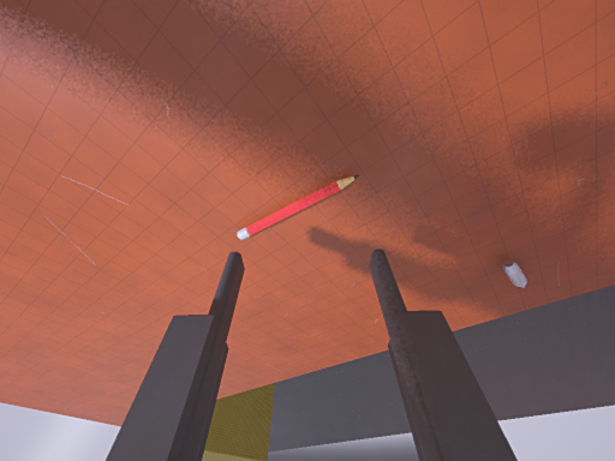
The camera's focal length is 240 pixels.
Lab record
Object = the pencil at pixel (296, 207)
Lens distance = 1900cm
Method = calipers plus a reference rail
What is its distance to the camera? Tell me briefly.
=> Roughly 18.6cm. The 1900cm figure must have the wrong number or unit.
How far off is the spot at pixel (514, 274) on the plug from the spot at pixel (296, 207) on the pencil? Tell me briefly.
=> It's about 21.9cm.
